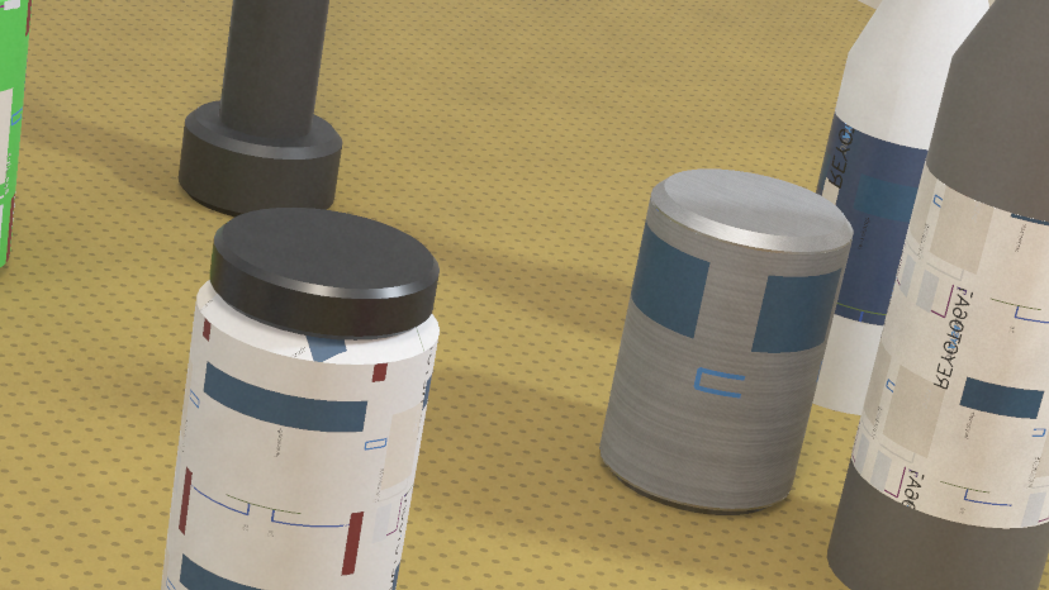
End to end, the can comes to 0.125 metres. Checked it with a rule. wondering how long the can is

0.125 metres

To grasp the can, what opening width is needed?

0.072 metres

